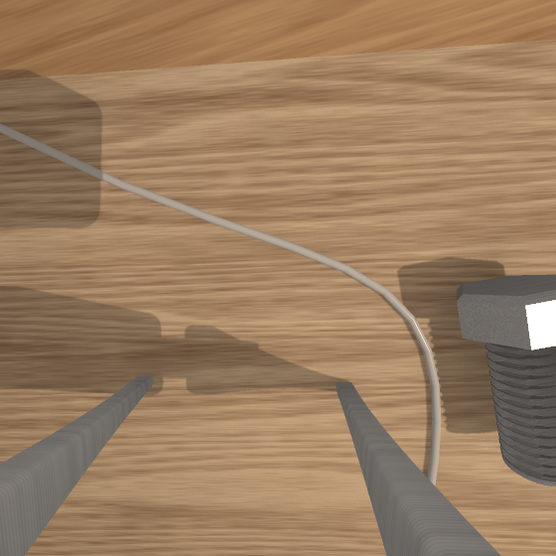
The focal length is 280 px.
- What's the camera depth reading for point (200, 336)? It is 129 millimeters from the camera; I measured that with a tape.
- 129 millimeters
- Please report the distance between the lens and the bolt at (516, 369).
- 101 millimeters
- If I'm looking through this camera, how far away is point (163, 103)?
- 120 millimeters
